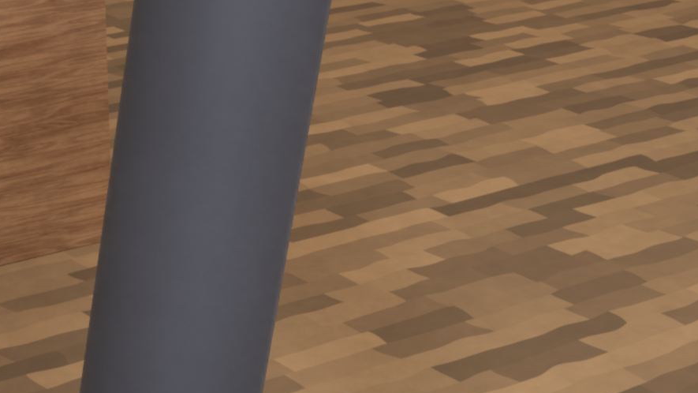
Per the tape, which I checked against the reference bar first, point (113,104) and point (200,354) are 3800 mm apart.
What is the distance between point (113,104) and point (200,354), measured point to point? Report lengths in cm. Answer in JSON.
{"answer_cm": 380}
